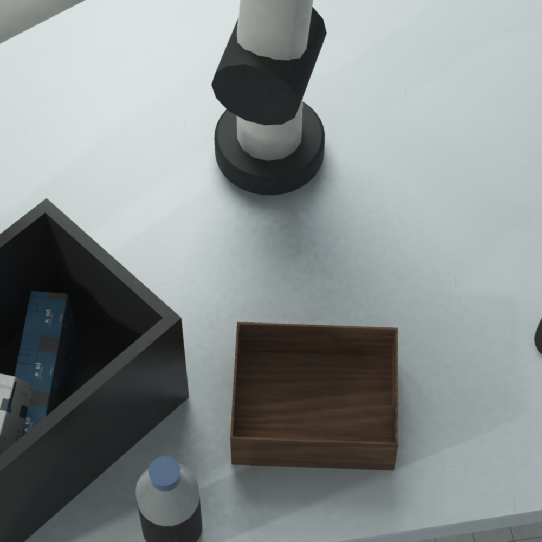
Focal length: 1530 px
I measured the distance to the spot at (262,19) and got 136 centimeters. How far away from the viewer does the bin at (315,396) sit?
143 centimeters
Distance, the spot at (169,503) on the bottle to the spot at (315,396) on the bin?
22 centimeters
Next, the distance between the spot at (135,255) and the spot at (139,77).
22 centimeters
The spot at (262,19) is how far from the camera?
136 centimeters
